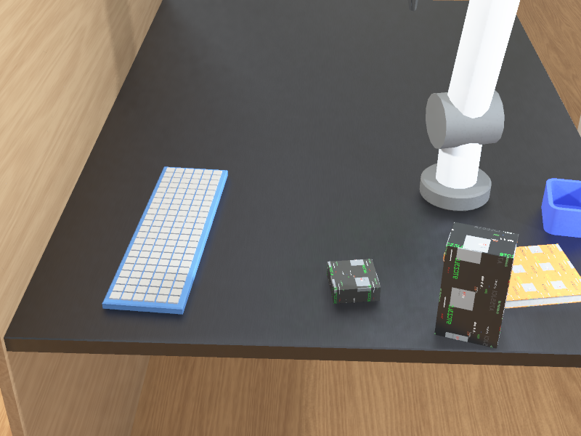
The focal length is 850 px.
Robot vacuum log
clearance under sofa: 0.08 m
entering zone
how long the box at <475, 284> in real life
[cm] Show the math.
Distance ≈ 127.2 cm
Endpoints: (463, 341), (484, 227)
Span in the image = √((484 - 463)² + (341 - 227)²) = 116 px
True span = distance · span in the image / focal length = 127.2 · 116 / 850 = 17.4 cm
